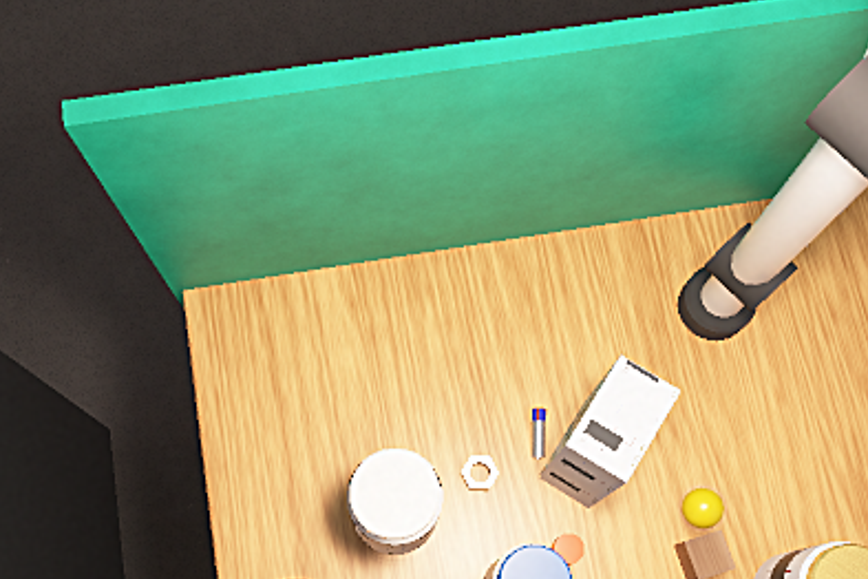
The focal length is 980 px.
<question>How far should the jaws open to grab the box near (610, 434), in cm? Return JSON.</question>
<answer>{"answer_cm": 6}</answer>
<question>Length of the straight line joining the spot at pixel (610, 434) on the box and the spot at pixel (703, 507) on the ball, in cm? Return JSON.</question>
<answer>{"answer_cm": 18}</answer>
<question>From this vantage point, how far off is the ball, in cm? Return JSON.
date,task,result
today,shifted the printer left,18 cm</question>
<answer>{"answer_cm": 94}</answer>
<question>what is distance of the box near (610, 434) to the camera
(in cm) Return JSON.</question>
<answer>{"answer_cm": 82}</answer>
